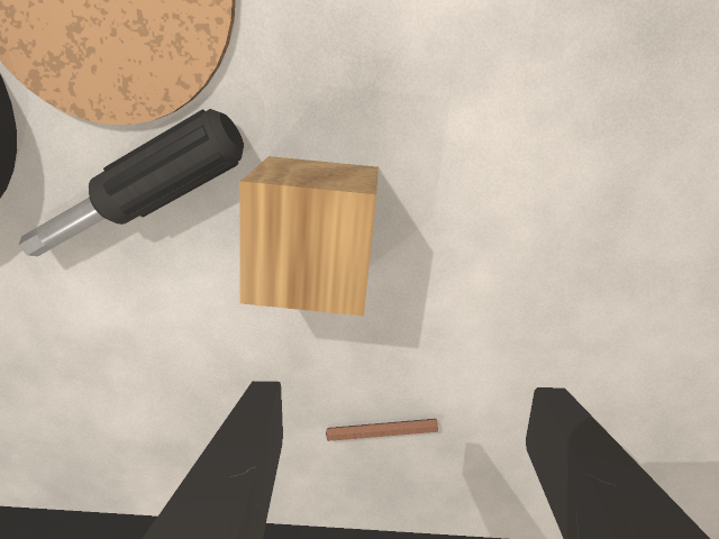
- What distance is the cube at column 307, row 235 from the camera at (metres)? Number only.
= 0.16
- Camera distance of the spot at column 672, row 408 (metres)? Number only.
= 0.22
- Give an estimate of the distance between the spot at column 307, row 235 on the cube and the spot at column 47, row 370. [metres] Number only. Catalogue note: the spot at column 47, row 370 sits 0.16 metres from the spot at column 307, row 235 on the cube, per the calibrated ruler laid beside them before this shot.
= 0.16
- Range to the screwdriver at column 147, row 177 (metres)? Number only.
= 0.18
